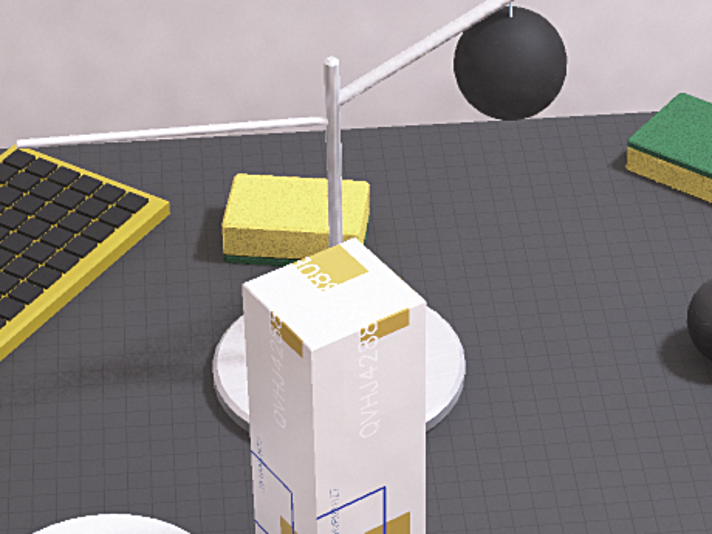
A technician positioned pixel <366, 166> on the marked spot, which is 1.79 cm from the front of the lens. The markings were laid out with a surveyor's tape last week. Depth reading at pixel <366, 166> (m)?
I think there's been a mix-up: it looks like 1.79 m, not 1.79 cm.
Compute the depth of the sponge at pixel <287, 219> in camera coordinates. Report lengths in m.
1.69 m
